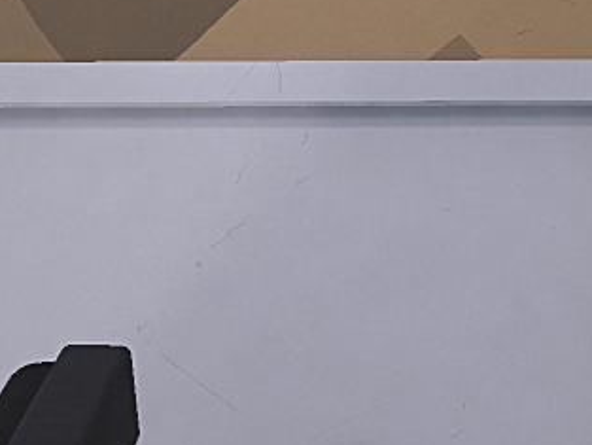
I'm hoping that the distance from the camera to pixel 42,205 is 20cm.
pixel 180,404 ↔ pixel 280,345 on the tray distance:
2cm
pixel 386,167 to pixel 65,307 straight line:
7cm
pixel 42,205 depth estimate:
21cm
